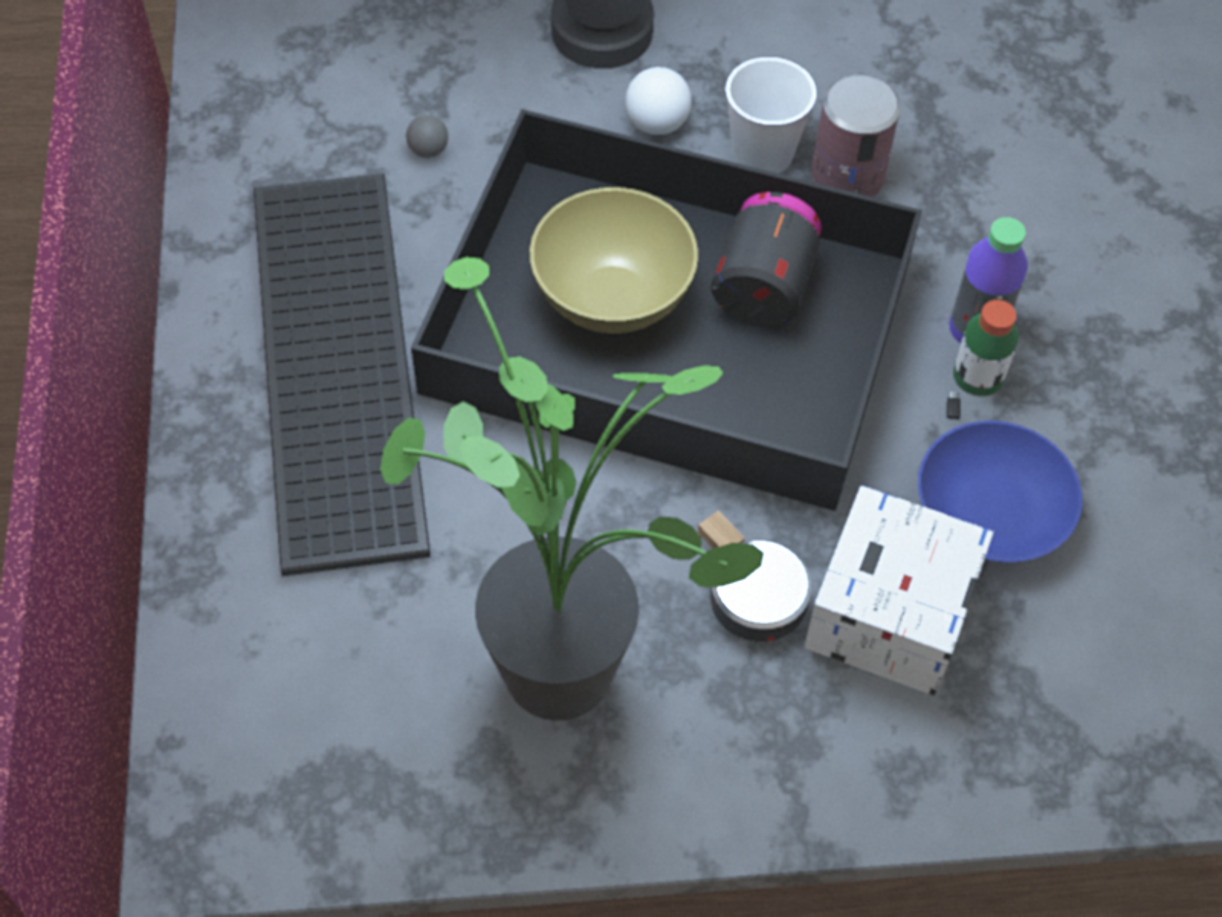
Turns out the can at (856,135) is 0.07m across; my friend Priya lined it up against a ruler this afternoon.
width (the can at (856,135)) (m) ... 0.07
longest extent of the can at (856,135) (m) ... 0.11
